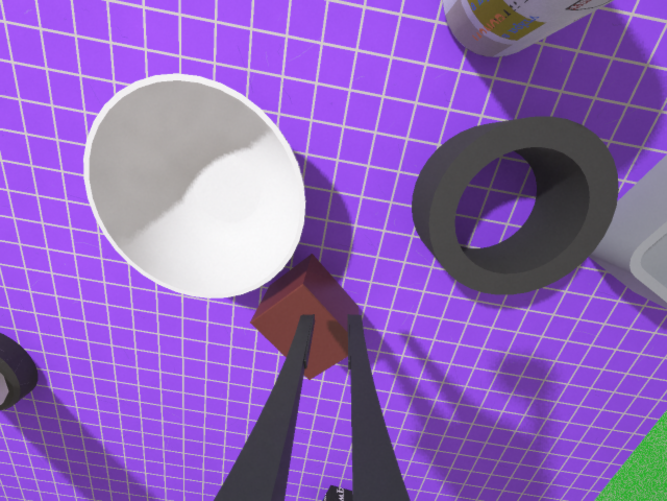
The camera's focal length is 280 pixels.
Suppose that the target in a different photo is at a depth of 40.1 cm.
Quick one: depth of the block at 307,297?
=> I'd say 18.3 cm.
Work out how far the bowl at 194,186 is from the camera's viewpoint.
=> 21.3 cm from the camera.
